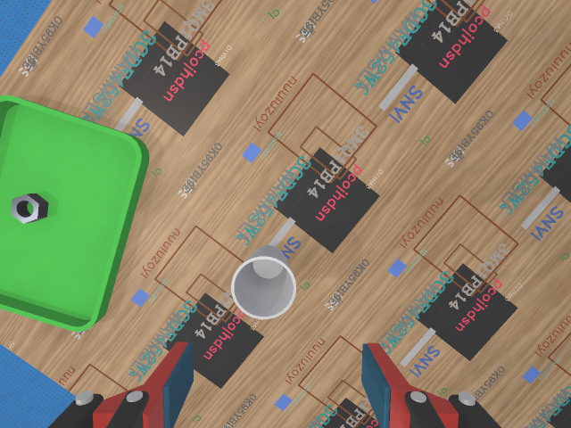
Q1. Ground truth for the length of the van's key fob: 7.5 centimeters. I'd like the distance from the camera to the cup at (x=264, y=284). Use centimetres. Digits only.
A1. 40.8

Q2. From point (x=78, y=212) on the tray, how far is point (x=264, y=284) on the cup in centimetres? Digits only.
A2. 25.3

